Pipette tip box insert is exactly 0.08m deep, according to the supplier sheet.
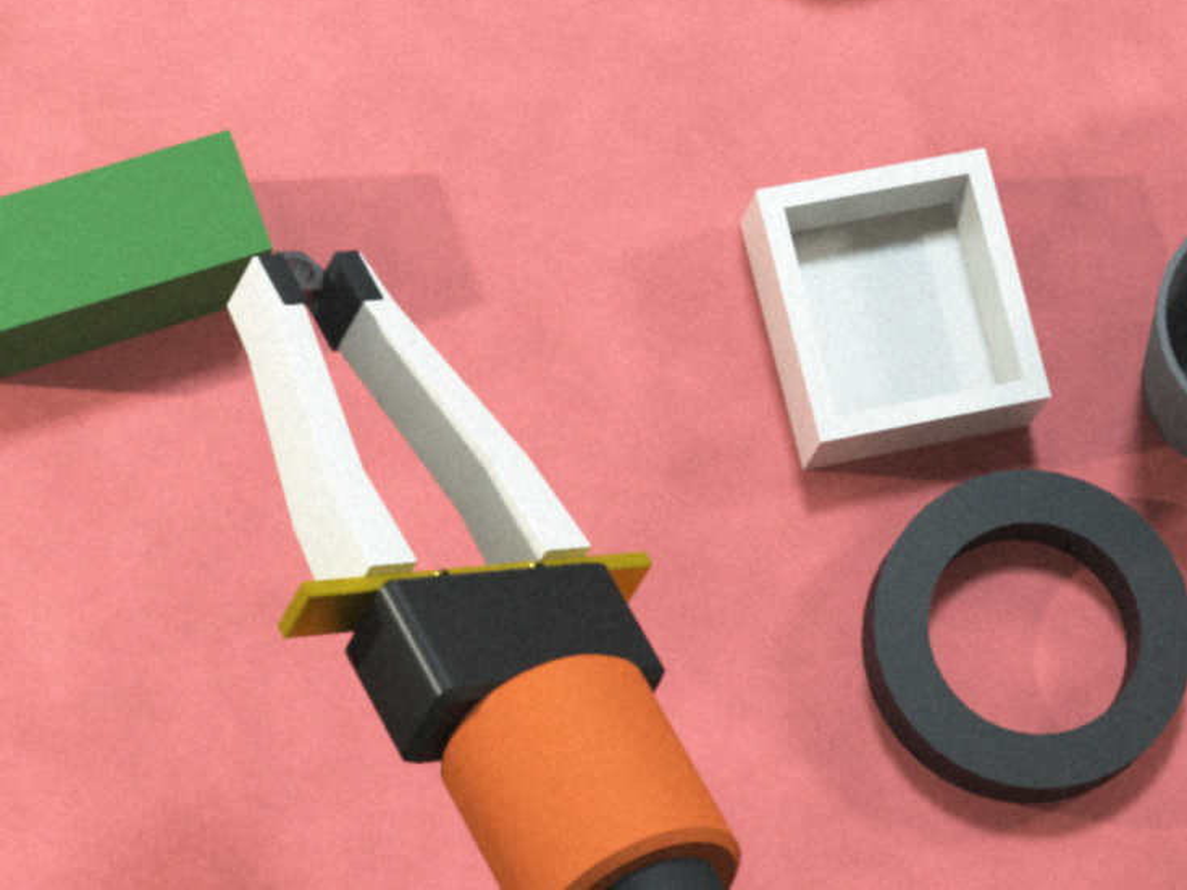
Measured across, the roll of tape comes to 0.12m.
